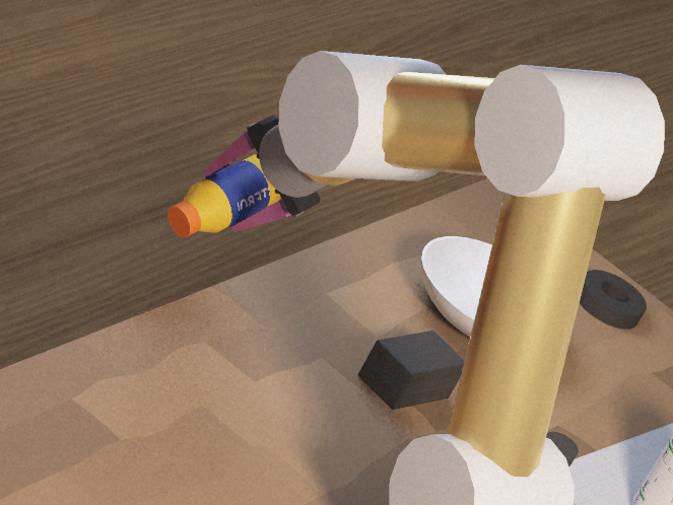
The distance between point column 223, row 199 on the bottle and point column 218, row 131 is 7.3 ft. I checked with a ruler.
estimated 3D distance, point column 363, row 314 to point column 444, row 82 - 1.6 ft
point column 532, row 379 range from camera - 8.5 ft
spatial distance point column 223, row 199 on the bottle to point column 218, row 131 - 7.3 ft
